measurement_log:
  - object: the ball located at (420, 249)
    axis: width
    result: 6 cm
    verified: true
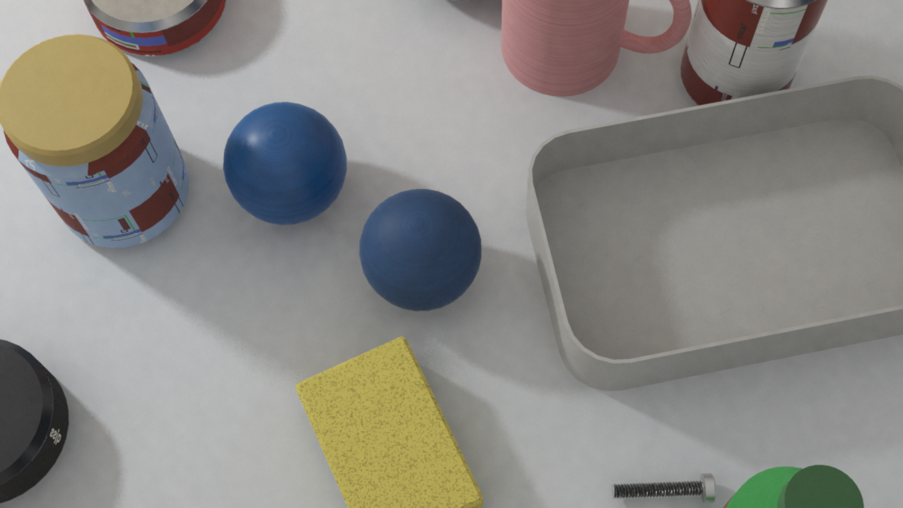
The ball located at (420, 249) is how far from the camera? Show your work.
Actual size ~ 6.0 cm (given)
Edge pixels: (359, 250), (480, 250)
Size in pixels = 480 - 359 = 121 px
Focal length ~ 1220 px
Distance from the camera = focal length * actual size / size in pixels = 1220 * 6.0 / 121 = 60.5 cm
